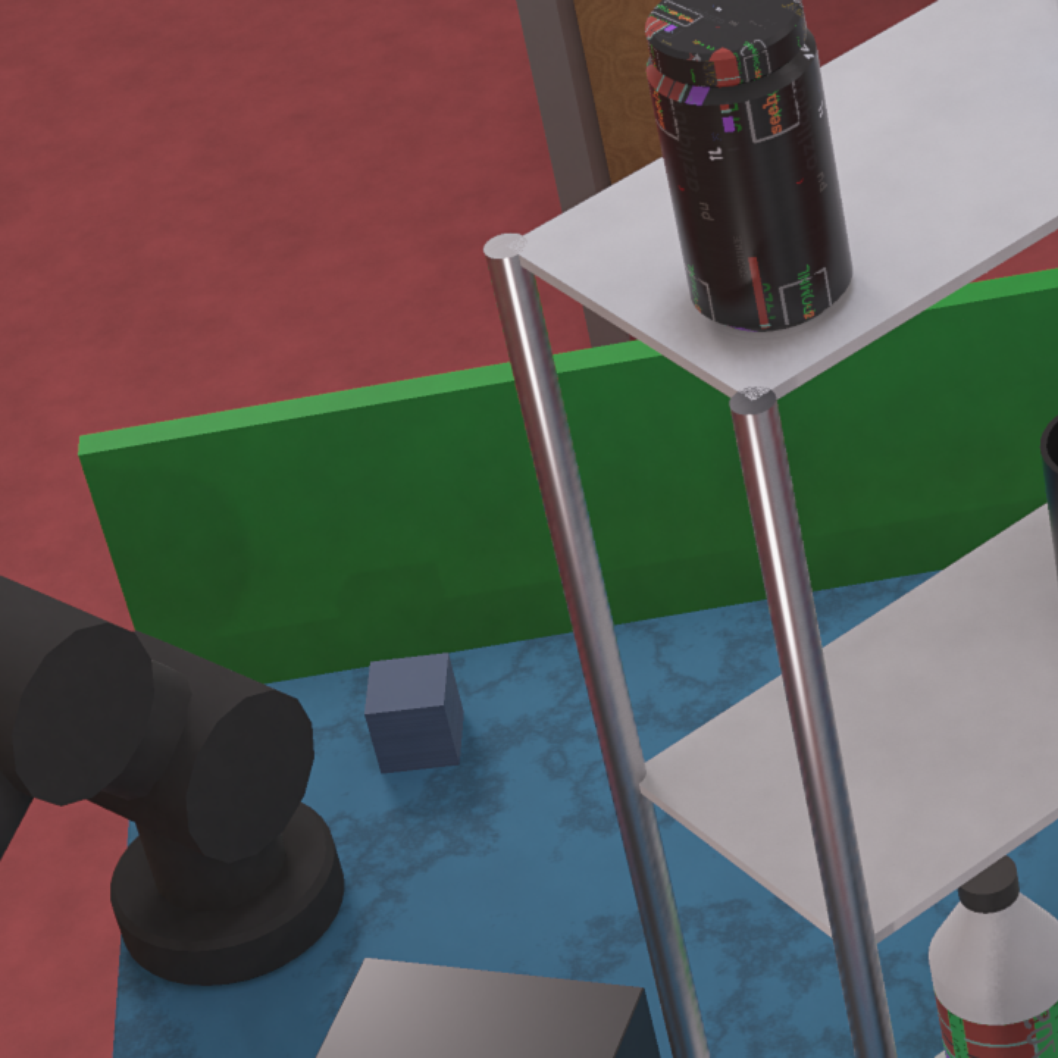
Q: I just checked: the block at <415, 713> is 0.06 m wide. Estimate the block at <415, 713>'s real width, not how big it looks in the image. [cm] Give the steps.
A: Actual size ≈ 6.0 cm (as stated)
There's nothing to calculate: the width is 6.0 cm.
